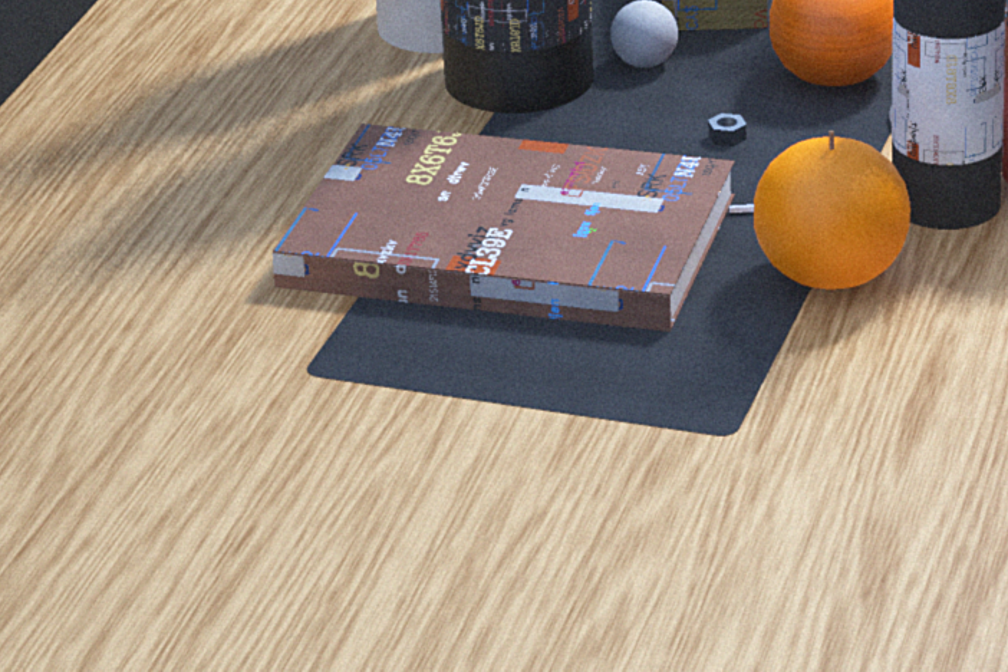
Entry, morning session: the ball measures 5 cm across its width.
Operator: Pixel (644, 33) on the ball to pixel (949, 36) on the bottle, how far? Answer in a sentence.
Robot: I get 34 cm.
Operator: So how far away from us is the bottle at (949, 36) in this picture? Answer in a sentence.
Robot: The depth is 235 cm.
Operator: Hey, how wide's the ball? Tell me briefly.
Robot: 5 cm
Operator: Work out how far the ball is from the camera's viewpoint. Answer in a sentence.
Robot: The depth is 262 cm.
